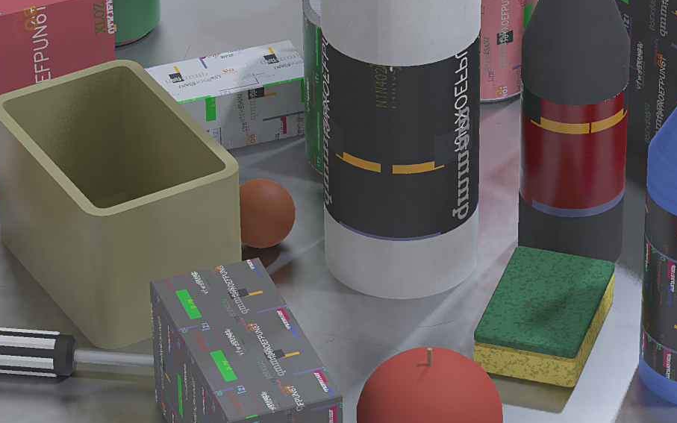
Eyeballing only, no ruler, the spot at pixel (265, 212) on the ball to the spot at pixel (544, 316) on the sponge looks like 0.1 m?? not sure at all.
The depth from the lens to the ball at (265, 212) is 2 m.
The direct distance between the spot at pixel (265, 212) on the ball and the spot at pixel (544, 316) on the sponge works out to 0.2 m.
